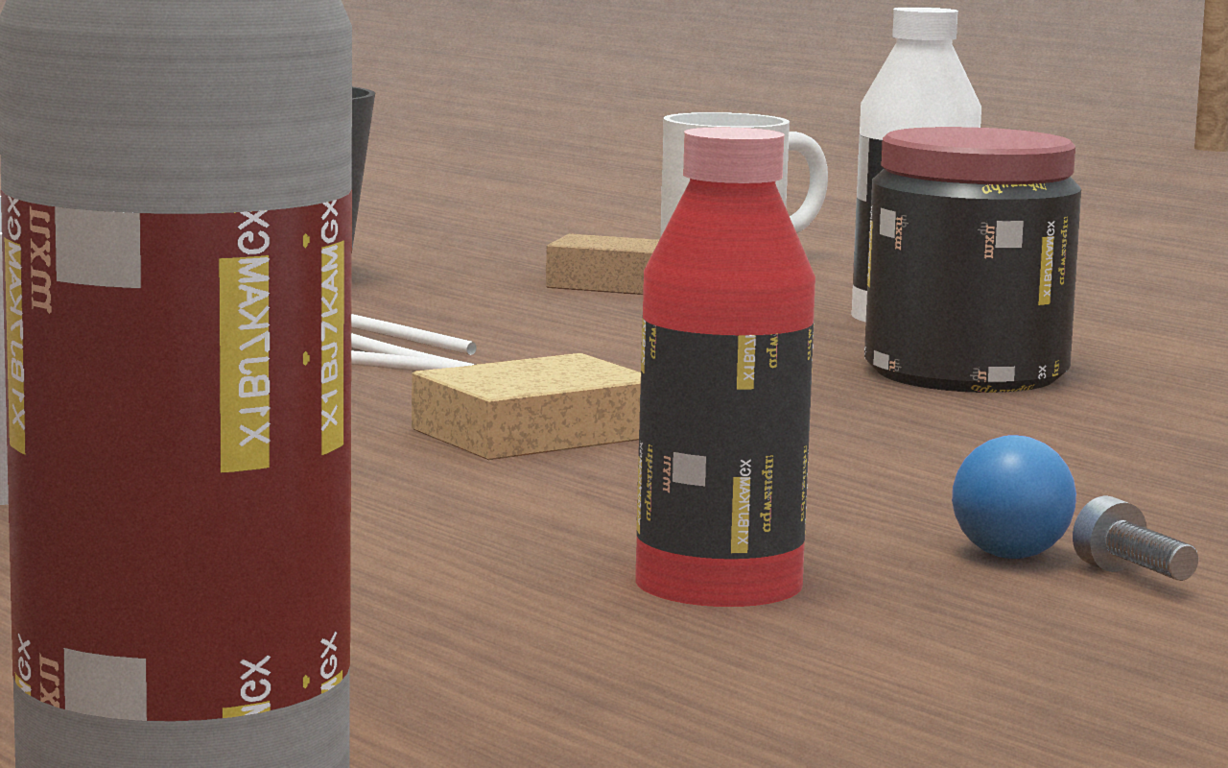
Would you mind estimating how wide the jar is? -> 3.4 in
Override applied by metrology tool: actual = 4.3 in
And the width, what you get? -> 4.3 in
